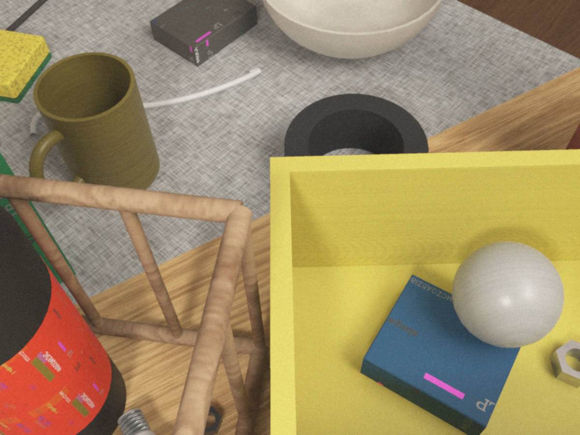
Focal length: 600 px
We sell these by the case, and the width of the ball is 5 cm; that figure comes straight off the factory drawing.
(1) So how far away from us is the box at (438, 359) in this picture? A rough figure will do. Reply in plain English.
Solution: 30 cm from the camera.
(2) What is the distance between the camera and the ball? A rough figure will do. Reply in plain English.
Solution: The depth is 27 cm.
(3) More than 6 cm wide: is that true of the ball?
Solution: Nope
